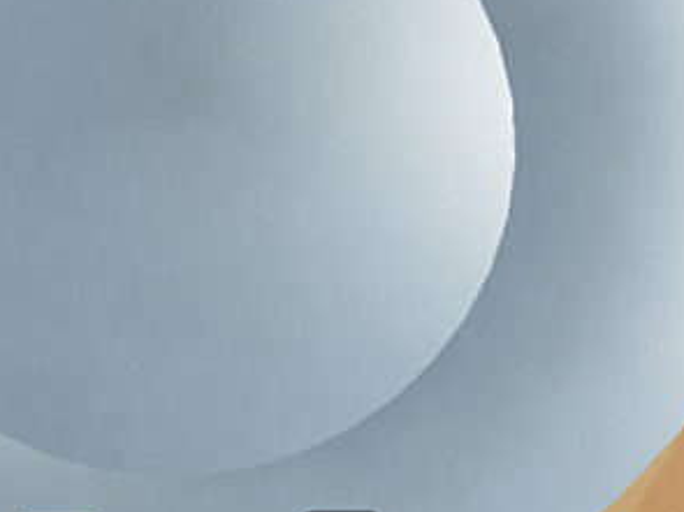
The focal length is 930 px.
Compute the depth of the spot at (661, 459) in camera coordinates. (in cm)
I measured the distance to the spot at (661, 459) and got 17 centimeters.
From what you told me, 17 centimeters.
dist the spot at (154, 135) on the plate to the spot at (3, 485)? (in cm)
I get 6.5 centimeters.
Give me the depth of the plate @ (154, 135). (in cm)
It's 13.1 centimeters away.
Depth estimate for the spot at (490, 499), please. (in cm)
Depth: 15.7 centimeters.
